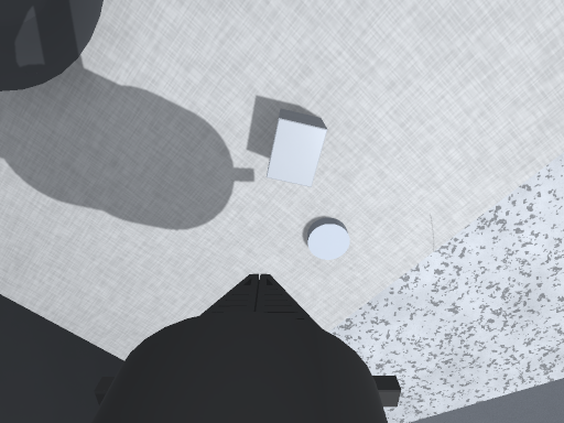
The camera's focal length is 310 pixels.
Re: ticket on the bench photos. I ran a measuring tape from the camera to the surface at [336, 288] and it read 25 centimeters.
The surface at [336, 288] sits 25 centimeters from the camera.
